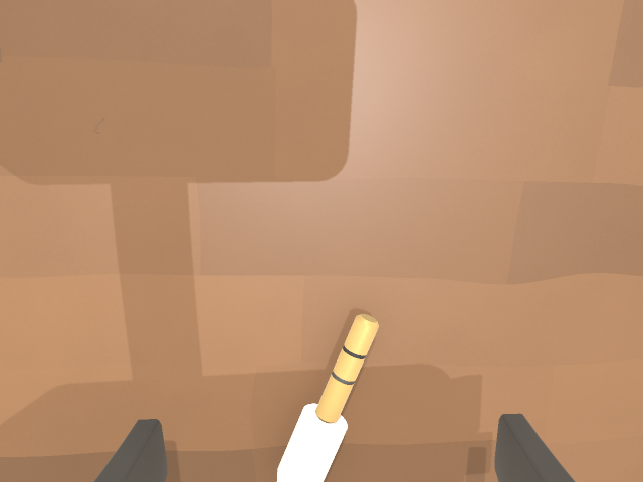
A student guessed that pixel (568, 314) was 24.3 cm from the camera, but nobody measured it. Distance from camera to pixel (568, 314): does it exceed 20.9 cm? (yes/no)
no

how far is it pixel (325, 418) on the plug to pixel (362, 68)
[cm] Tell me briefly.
Looks like 8.8 cm.

